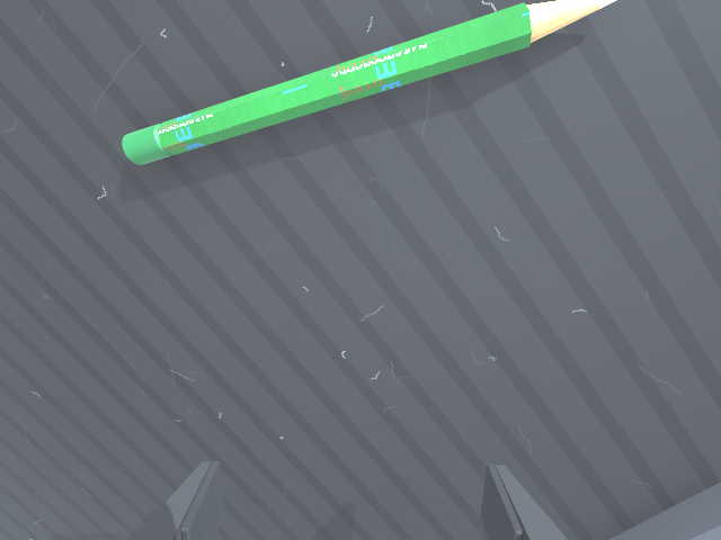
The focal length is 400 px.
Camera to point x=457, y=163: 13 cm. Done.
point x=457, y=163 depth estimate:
13 cm
